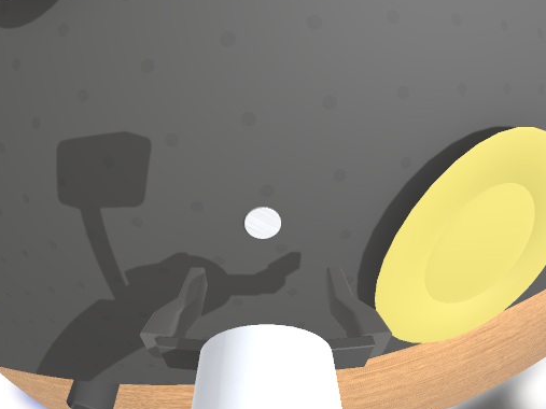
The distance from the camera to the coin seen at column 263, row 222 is 176 mm.
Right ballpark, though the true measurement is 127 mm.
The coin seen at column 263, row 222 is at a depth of 127 mm.
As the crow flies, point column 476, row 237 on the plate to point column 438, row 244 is 29 mm.
